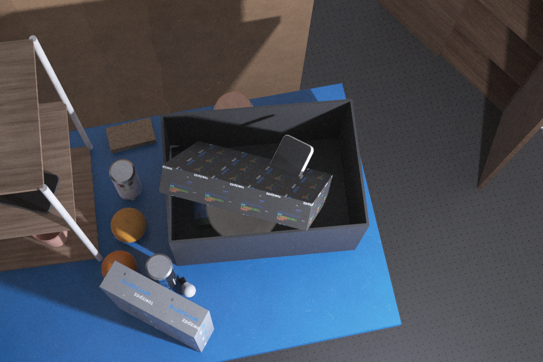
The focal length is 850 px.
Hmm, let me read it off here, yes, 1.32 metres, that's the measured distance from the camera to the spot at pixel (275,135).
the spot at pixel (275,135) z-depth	1.32 metres
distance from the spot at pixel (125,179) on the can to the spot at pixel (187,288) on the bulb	0.19 metres
